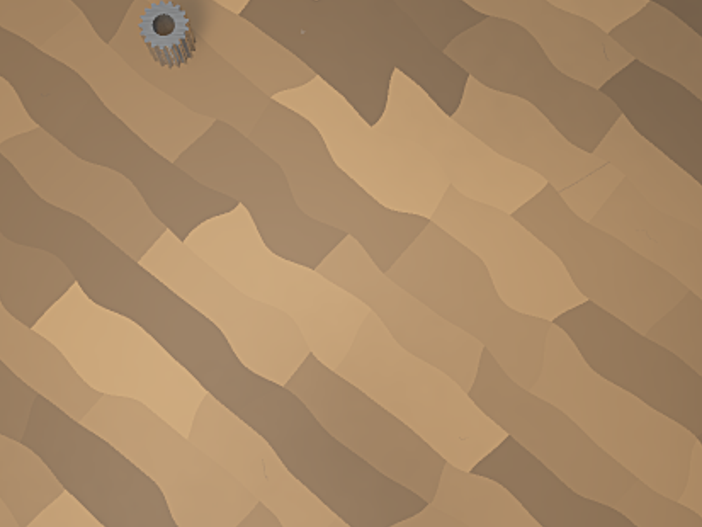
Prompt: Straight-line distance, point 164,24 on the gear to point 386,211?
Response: ~158mm

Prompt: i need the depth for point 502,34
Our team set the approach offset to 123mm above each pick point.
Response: 377mm from the camera.

